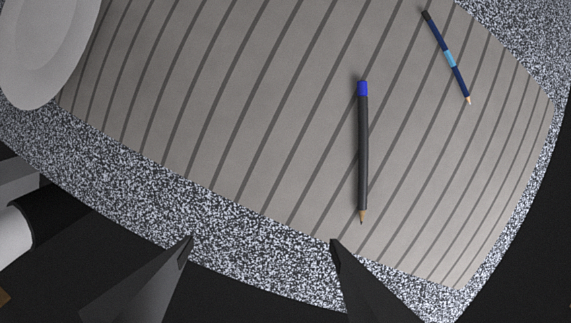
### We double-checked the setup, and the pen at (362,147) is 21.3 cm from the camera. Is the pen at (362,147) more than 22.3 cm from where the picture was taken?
Nope.

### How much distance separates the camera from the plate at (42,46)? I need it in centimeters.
19.4 cm.

